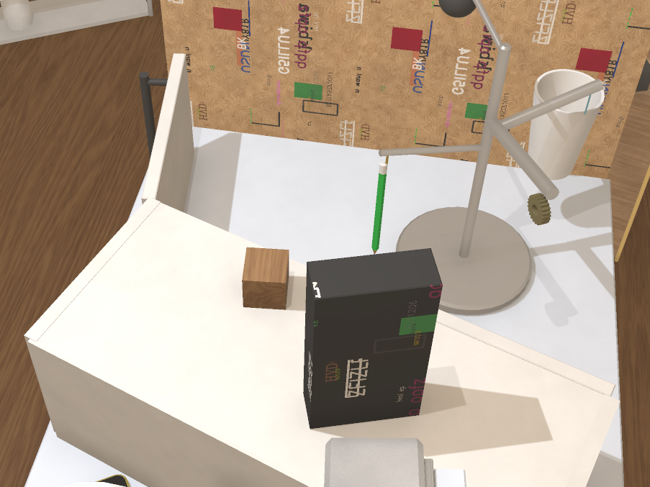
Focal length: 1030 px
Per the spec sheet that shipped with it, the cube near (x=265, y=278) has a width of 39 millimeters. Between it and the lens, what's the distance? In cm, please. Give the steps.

True span ~ 3.9 cm, as given
Opposite edges: (243, 277), (288, 279)
Span in pixels = sqrt((288 - 243)**2 + (279 - 277)**2) = 45 px
Depth = focal length * true span / span in pixels = 1030 * 3.9 / 45 = 89.3 cm
